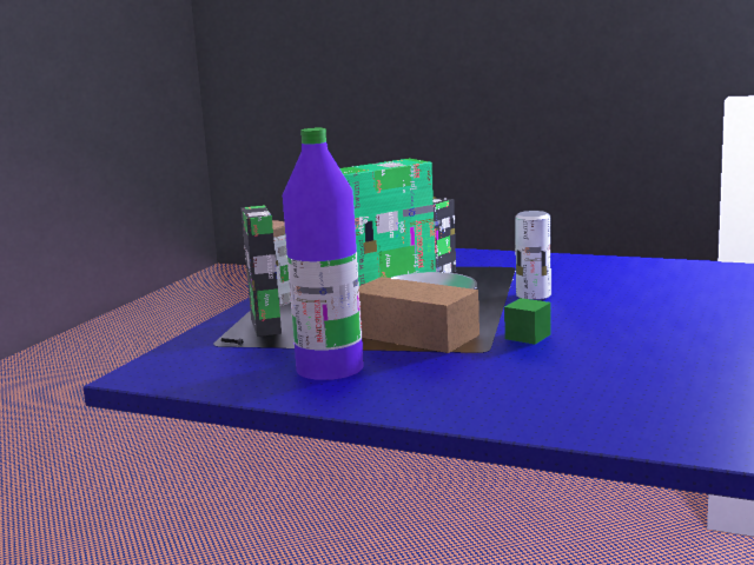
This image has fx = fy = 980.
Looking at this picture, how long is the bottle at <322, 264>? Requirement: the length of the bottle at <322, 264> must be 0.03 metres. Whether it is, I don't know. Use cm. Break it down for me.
Distance from the camera ≈ 121.5 cm
Edge pixels: (313, 128), (329, 379)
Span in the image = √((329 - 313)² + (379 - 128)²) = 252 px
Actual span = distance from the camera × span in the image / focal length = 121.5 × 252 / 980 = 31.2 cm
